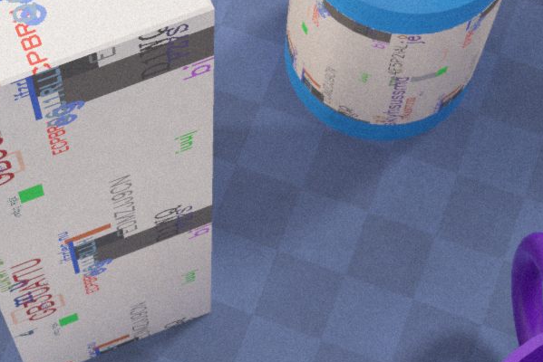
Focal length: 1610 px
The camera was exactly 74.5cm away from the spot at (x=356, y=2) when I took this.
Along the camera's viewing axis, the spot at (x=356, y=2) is 74.5cm out.
